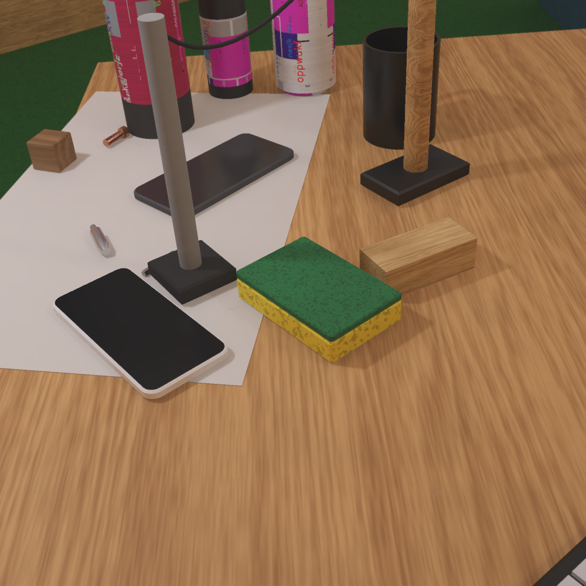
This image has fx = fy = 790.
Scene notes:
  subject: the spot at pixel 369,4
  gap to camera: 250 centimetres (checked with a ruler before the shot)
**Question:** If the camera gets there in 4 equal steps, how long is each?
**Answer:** 62.5 centimetres

